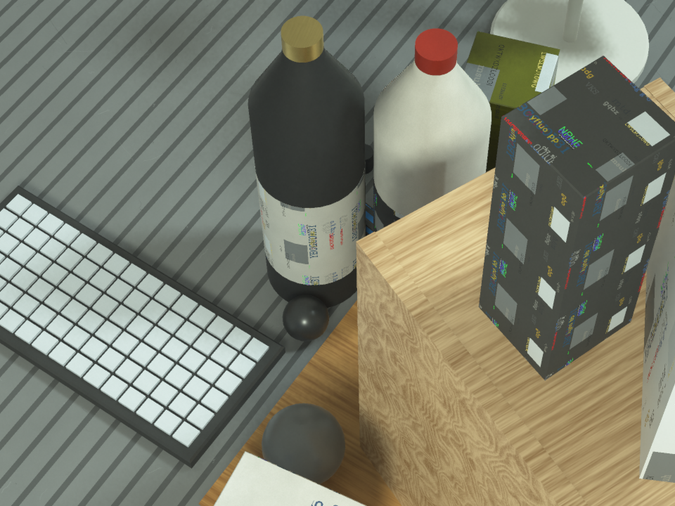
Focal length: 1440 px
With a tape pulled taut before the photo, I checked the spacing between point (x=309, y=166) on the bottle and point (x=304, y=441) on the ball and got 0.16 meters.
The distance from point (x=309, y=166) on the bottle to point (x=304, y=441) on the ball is 0.16 meters.
